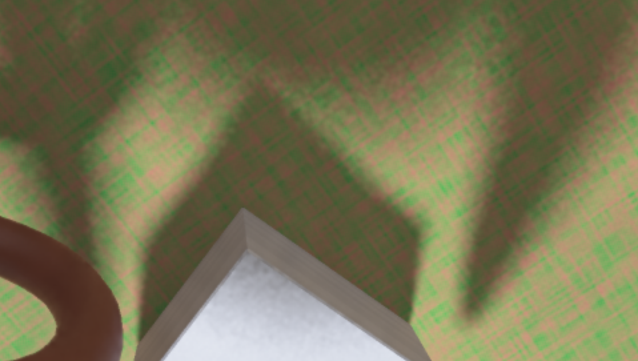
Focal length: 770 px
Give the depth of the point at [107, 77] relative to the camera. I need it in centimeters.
The z-distance from the camera to the point at [107, 77] is 14.6 cm.

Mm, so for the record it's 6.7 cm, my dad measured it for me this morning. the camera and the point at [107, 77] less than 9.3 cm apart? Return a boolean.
true

